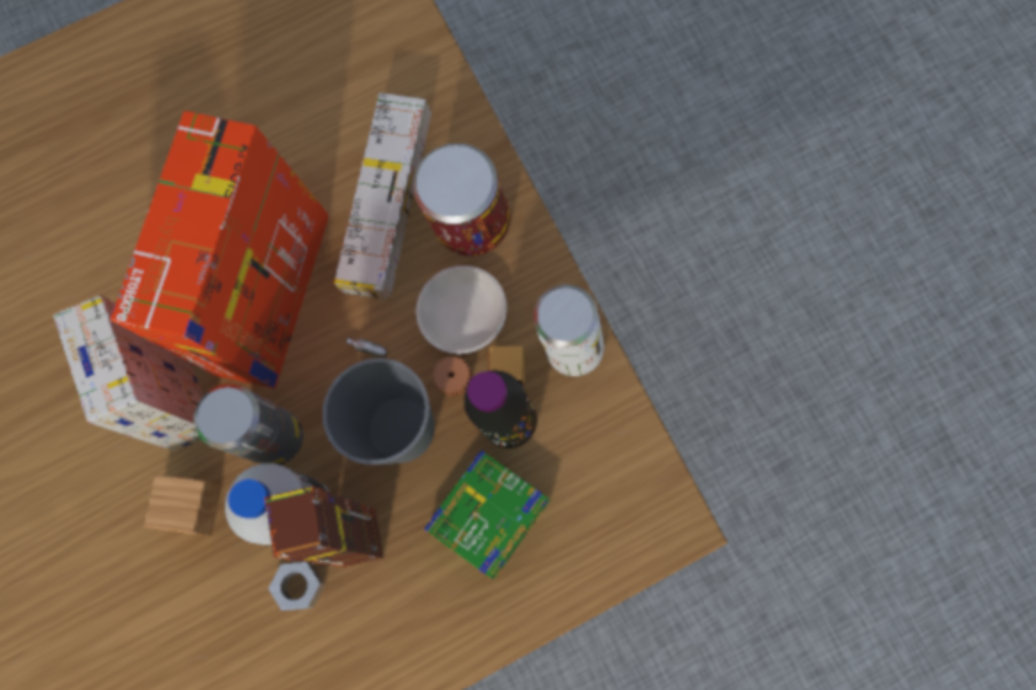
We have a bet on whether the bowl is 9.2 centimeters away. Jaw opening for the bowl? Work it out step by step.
Depth: about 111.3 cm
Edge pixels: (417, 309), (504, 309)
Apparent span = 504 - 417 = 87 px
Focal length: about 1190 px
Physical span = depth * apparent span / focal length = 111.3 * 87 / 1190 = 8.1 cm
